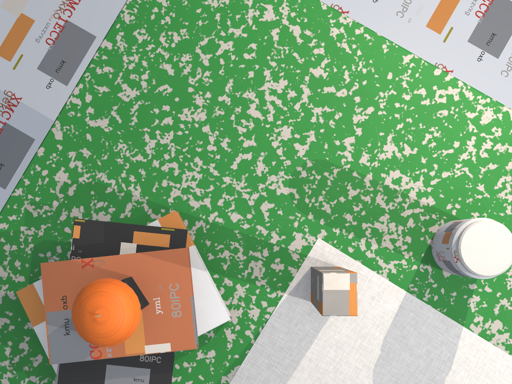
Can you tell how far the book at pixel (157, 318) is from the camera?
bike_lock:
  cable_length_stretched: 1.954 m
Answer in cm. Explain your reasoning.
Actual size ≈ 17.6 cm
Endpoints: (44, 313), (193, 298)
Size in the image = √((193 - 44)² + (313 - 298)²) = 150 px
Focal length ≈ 810 px
Distance = focal length × actual size / size in the image = 810 × 17.6 / 150 = 95.0 cm
